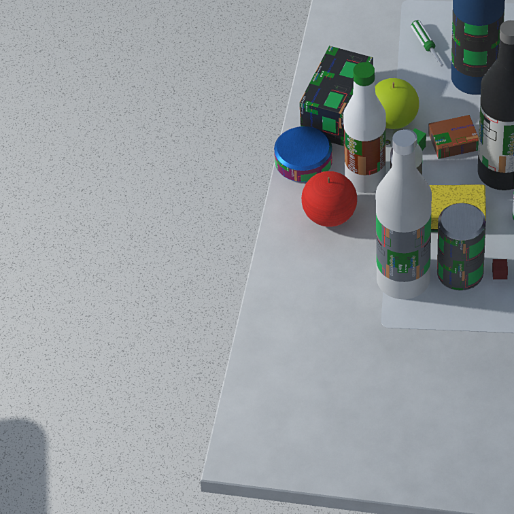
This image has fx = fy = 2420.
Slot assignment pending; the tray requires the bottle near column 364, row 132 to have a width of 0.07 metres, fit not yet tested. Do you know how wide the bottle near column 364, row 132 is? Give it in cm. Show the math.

Depth: about 342.8 cm
Opposite edges: (344, 127), (386, 127)
Span in the image = 386 - 344 = 42 px
True span = depth * span in the image / focal length = 342.8 * 42 / 2420 = 5.9 cm
